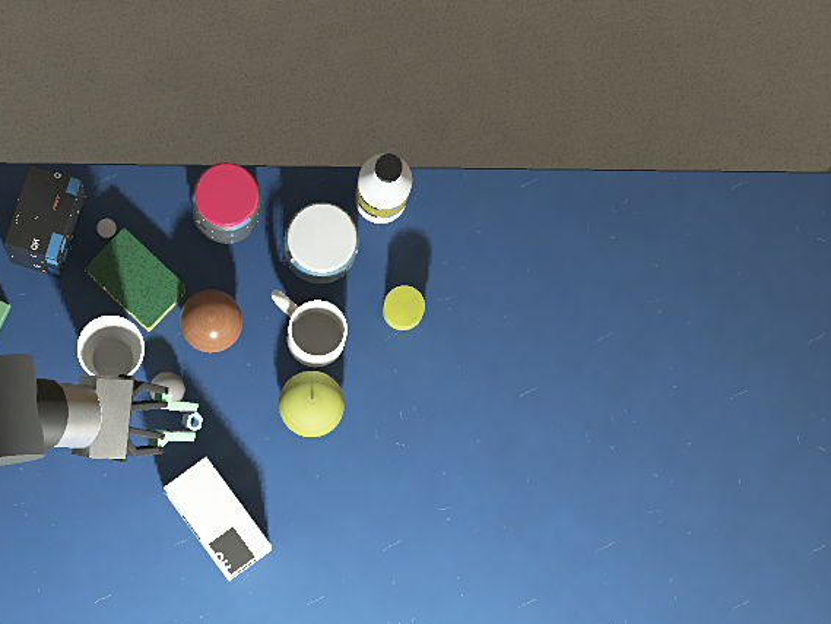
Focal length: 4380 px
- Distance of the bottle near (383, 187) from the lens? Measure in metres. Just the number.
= 4.9
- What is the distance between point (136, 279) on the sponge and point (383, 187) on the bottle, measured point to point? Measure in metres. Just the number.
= 0.3
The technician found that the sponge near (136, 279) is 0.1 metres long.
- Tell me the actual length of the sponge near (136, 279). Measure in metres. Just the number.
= 0.1
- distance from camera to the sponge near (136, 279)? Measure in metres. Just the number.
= 4.9
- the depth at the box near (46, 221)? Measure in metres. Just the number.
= 4.8
